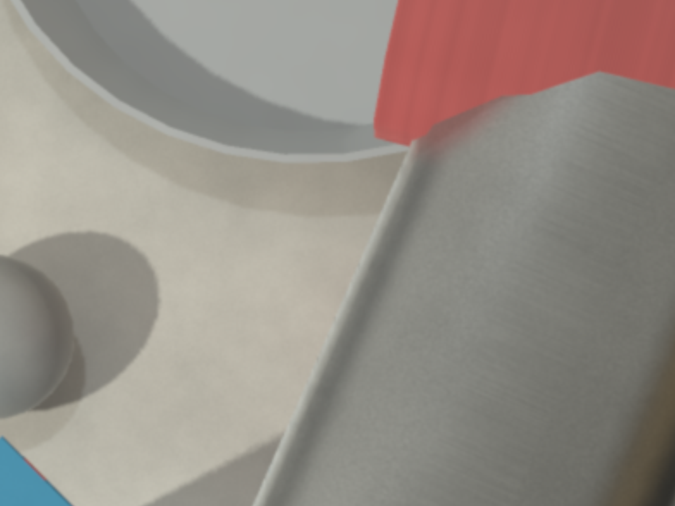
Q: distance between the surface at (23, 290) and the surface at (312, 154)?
111 millimeters
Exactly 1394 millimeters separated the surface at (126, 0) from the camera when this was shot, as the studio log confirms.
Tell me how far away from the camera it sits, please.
1394 millimeters
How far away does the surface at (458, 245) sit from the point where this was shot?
717 millimeters
